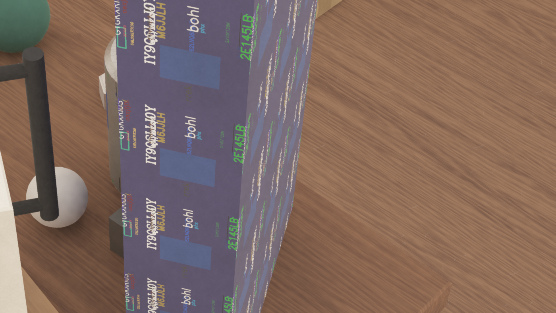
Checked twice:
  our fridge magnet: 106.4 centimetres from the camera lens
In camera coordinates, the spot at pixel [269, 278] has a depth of 73.4 centimetres.
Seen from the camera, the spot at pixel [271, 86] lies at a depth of 54.2 centimetres.
